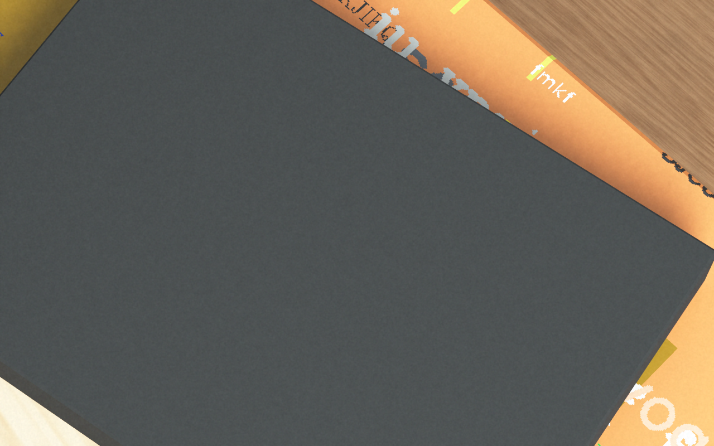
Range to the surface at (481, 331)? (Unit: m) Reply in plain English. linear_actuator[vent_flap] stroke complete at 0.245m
Seen from the camera, the surface at (481, 331) lies at a depth of 0.577m.
